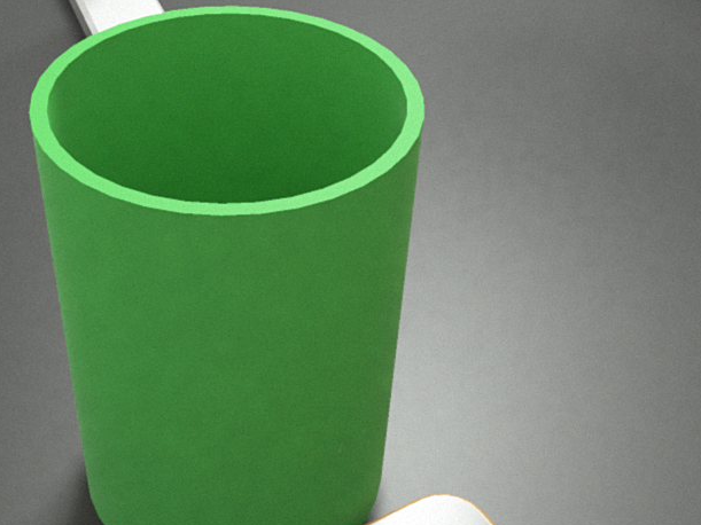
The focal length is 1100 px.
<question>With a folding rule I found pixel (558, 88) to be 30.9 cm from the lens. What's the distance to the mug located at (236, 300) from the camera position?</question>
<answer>14 cm.</answer>
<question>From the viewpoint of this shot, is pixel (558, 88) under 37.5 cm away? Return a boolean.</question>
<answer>True</answer>
